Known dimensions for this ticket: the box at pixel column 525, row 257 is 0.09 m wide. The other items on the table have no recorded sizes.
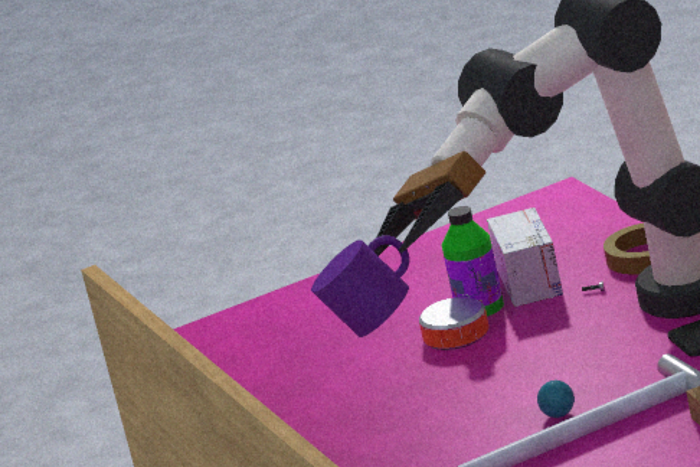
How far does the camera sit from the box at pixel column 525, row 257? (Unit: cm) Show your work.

Real span = 9.0 cm (given)
Edge pixels: (496, 264), (553, 249)
Span in the image = √((553 - 496)² + (264 - 249)²) = 59 px
Focal length ≈ 3090 px
Depth = focal length × real span / span in the image = 3090 × 9.0 / 59 = 471.4 cm
